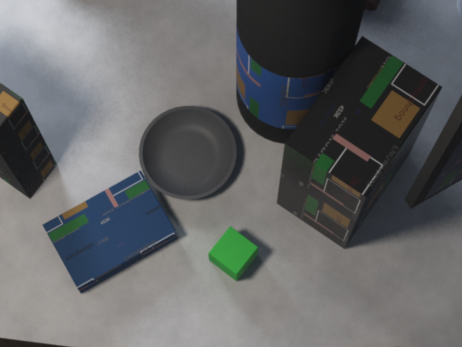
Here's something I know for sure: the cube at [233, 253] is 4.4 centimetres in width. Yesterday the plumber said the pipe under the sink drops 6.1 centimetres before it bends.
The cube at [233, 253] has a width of 4.4 centimetres.
